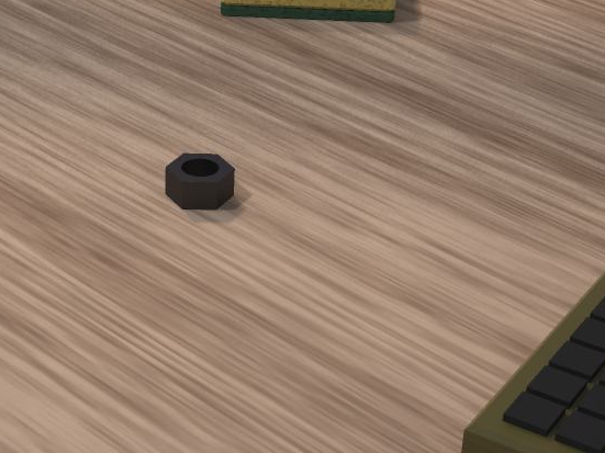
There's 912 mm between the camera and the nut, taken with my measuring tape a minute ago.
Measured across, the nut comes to 36 mm.
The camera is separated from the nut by 912 mm.
